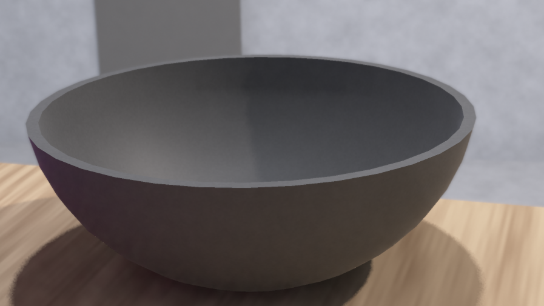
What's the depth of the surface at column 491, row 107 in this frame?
103.1 inches
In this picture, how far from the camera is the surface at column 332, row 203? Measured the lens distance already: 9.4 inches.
9.4 inches
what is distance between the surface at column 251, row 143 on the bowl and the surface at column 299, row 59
1.1 inches
